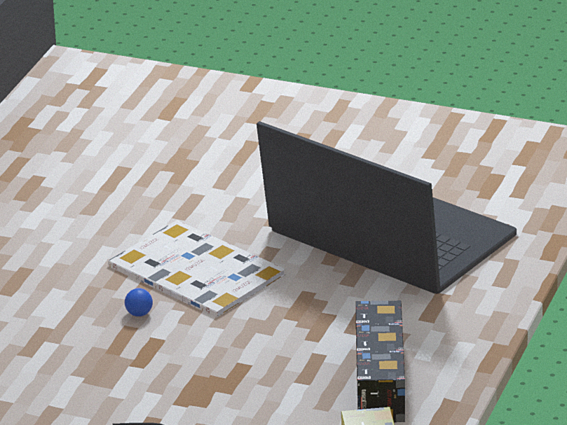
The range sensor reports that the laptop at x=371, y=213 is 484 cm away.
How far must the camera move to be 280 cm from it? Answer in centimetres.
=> 204 cm
